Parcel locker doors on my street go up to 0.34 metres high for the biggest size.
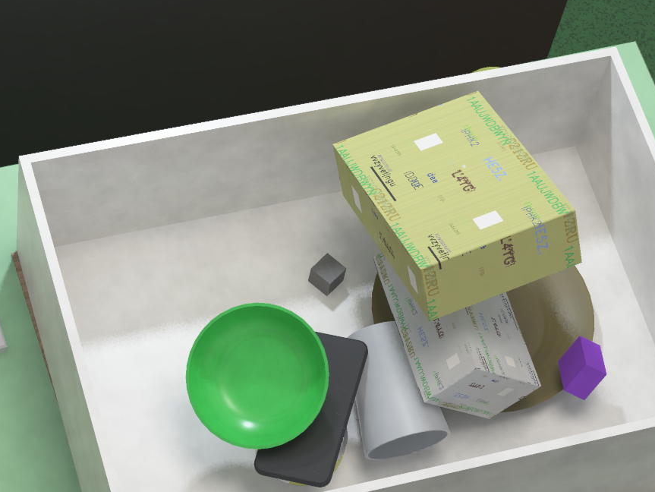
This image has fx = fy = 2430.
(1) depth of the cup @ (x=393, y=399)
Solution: 2.27 metres
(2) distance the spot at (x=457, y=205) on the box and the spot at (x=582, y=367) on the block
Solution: 0.22 metres
